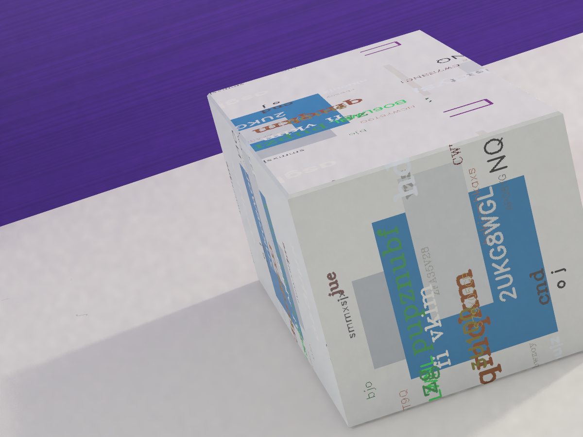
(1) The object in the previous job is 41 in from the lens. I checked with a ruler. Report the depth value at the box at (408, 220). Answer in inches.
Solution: 16 in
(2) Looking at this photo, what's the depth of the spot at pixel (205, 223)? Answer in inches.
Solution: 23.8 in
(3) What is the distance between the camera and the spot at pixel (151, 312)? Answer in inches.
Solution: 21 in
